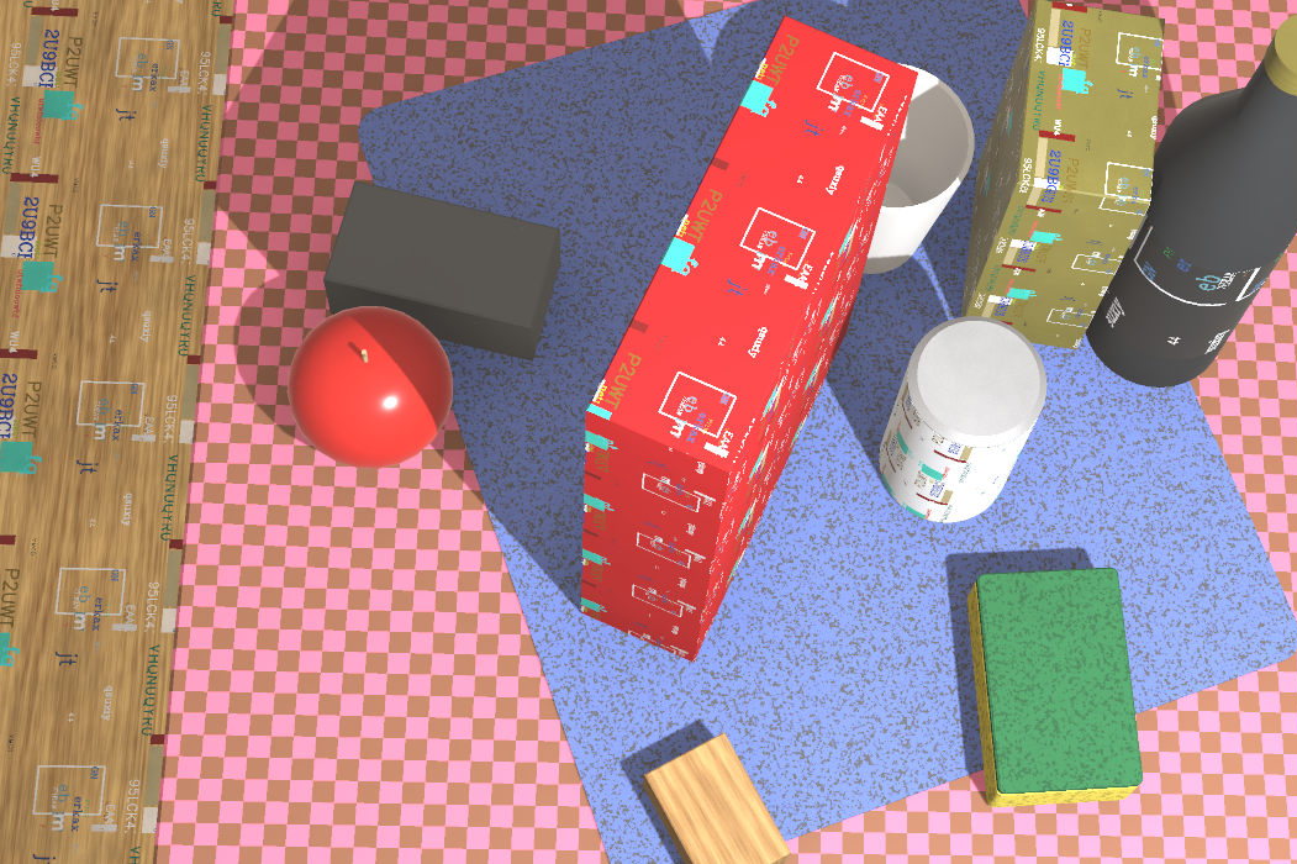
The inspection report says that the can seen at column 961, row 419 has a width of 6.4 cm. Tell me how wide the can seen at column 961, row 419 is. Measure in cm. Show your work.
True span = 6.4 cm (your figure)
Answer: 6.4 cm
